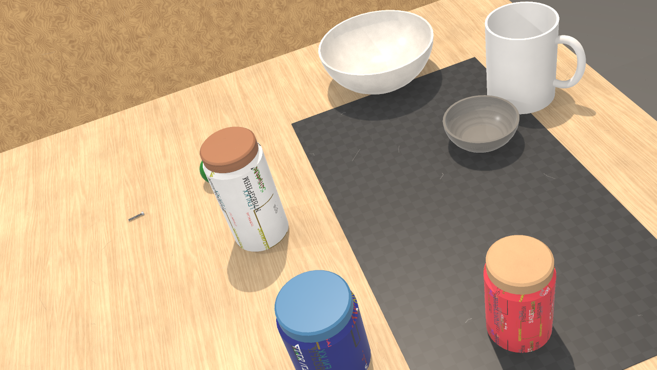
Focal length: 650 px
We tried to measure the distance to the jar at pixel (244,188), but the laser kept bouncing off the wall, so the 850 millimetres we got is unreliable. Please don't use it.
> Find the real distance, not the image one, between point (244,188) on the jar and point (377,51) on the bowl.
roughly 405 millimetres
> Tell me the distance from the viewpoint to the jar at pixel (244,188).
It's about 688 millimetres away.
